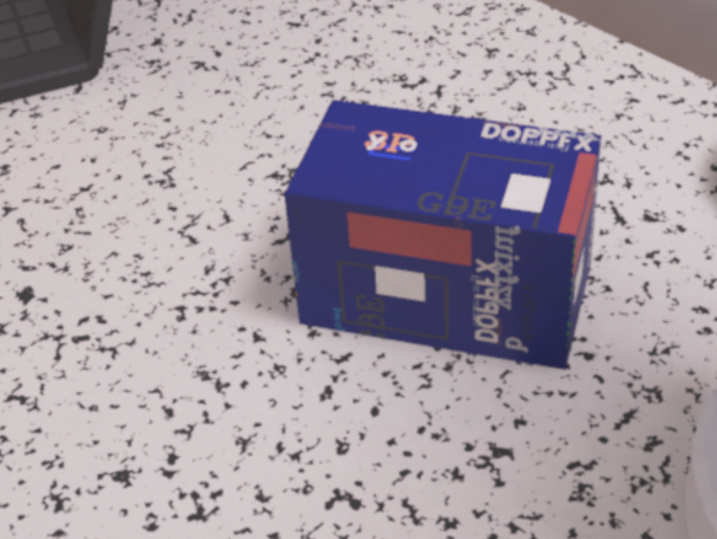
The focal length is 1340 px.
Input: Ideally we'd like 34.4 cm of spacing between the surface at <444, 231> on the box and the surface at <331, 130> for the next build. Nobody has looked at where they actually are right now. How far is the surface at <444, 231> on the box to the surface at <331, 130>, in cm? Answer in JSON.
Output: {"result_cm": 7.3}
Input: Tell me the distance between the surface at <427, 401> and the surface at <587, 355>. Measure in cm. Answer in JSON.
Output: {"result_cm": 7.1}
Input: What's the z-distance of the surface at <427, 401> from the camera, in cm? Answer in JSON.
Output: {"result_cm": 54.5}
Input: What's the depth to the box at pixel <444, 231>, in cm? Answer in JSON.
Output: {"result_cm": 51.9}
